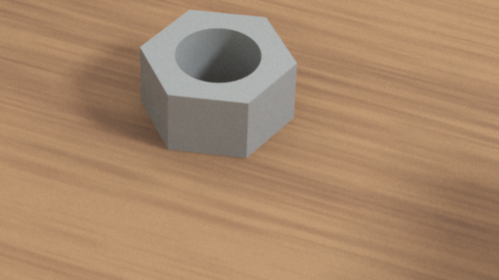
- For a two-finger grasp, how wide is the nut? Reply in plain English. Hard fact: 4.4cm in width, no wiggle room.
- The true width of the nut is 4.4cm.
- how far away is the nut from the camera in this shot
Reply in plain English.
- The range from the camera to the nut is 48.2cm.
